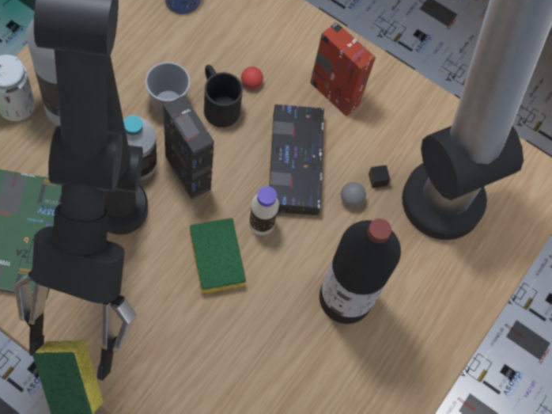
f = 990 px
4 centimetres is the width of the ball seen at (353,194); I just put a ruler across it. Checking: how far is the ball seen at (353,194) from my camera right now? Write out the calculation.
Physical size ≈ 4.0 cm, as given
Edge pixels: (341, 194), (365, 194)
Size in pixels = 365 - 341 = 24 px
Depth = focal length * physical size / size in pixels = 990 * 4.0 / 24 = 165.0 cm
